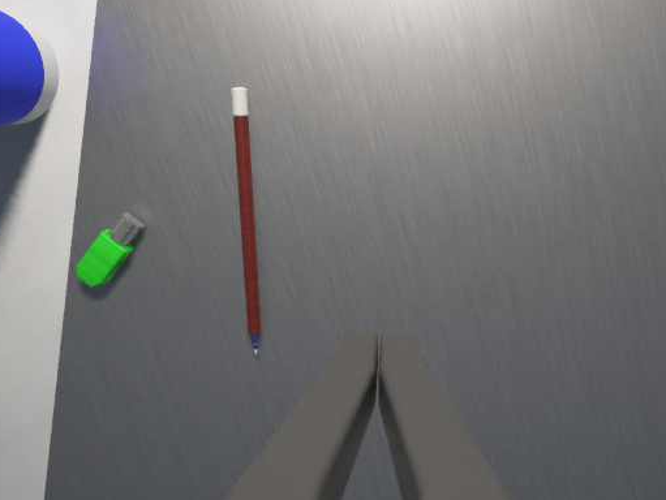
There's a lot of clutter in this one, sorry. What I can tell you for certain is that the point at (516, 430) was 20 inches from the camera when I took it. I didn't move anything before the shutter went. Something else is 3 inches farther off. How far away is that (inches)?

23 inches.

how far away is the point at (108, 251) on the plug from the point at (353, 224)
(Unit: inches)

7.1 inches.

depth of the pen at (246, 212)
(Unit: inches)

18.9 inches.

